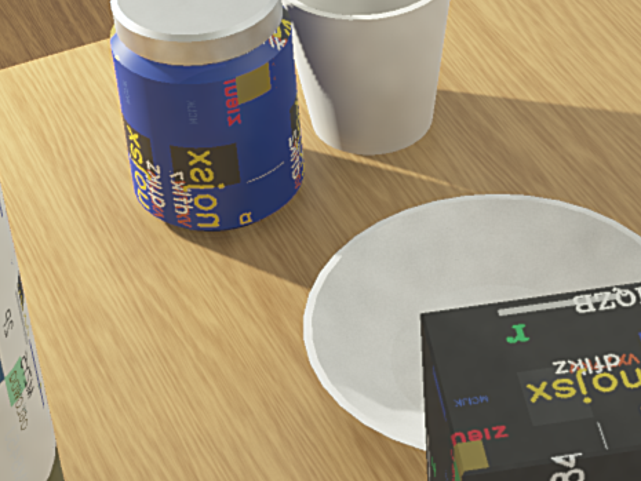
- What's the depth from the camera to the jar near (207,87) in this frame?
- 76.2 centimetres
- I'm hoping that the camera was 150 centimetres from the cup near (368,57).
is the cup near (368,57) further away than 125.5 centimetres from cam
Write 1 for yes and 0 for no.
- 0
